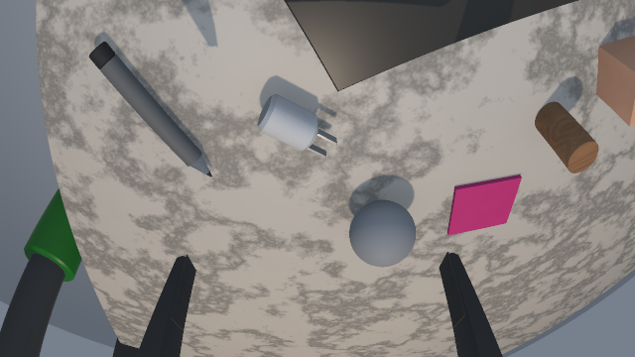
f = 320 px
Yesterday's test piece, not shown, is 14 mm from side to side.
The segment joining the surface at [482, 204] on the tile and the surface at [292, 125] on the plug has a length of 204 mm.
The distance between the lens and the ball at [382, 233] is 239 mm.
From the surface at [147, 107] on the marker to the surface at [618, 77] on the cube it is 345 mm.
